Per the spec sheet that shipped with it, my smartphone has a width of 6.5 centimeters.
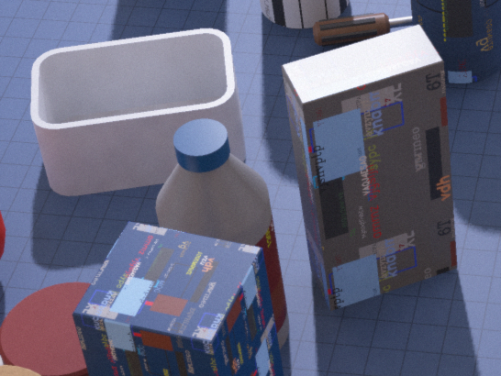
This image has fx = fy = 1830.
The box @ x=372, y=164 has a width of 9.1 centimeters.
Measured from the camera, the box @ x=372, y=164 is 106.5 centimeters away.
